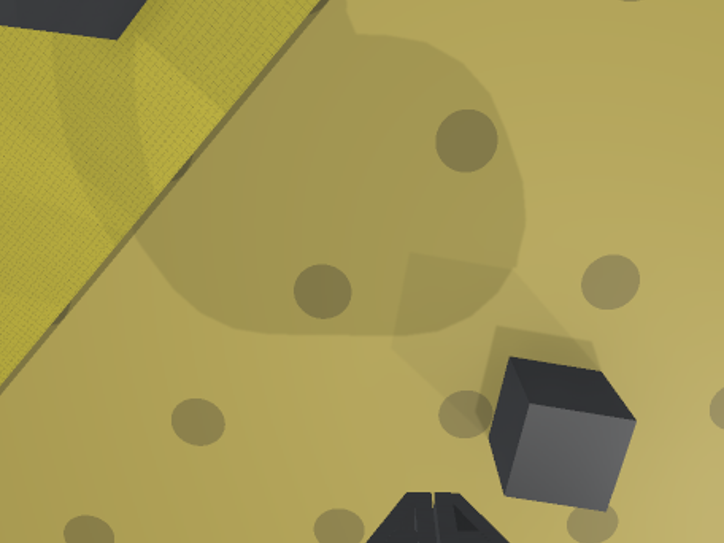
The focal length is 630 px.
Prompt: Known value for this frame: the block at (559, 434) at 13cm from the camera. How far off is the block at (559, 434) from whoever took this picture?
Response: 13cm

